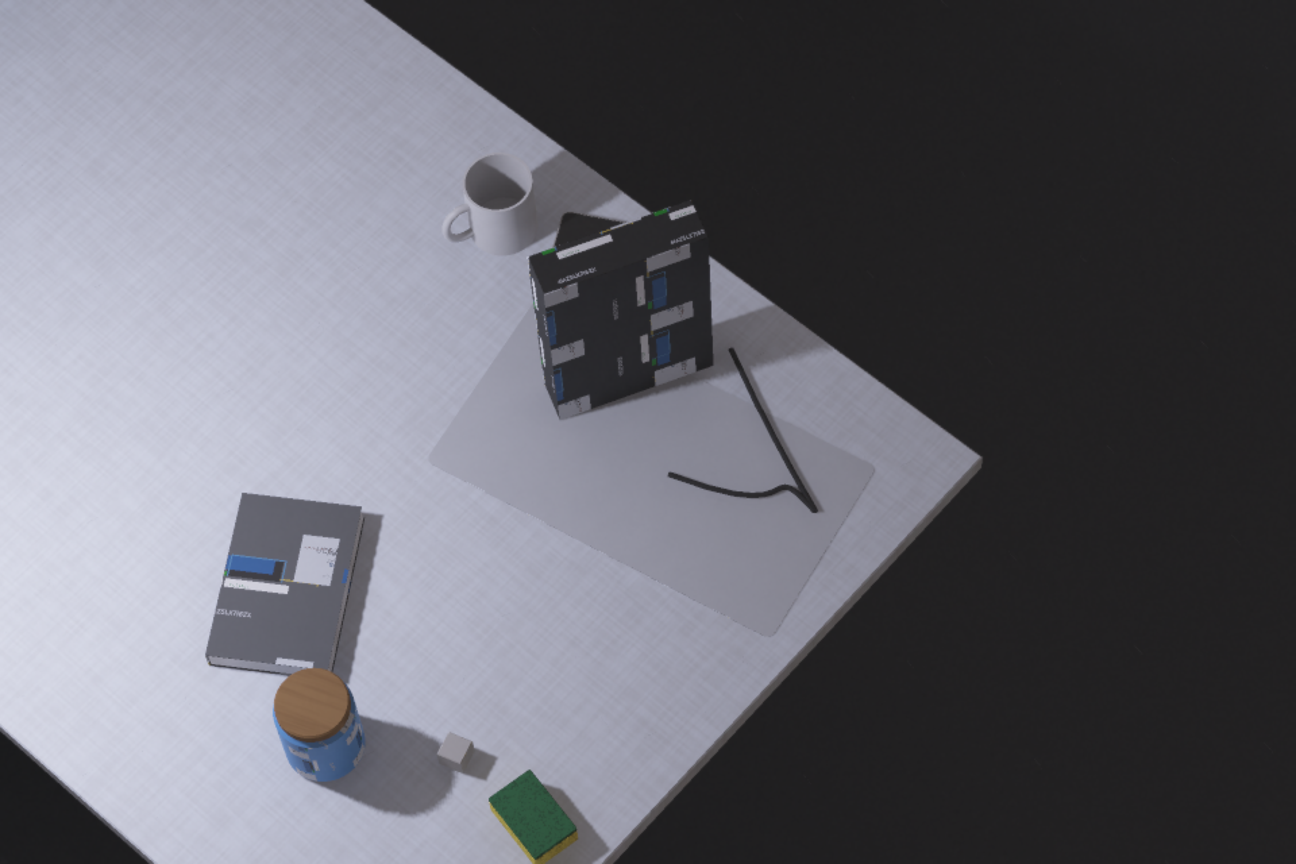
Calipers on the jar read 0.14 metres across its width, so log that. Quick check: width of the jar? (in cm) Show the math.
Actual span = 14.0 cm, as given
So the width is 14.0 cm.
